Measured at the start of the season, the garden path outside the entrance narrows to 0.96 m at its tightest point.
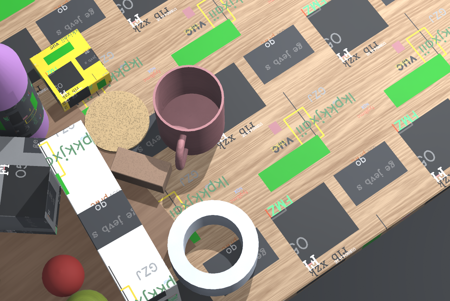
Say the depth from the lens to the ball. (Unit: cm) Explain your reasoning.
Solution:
True span ≈ 5.3 cm
Edges: (44, 285), (82, 266)
Span in the image = √((82 − 44)² + (285 − 266)²) = 42 px
Focal length ≈ 1010 px
Distance = focal length × true span ÷ span in the image = 1010 × 5.3 ÷ 42 = 127.5 cm
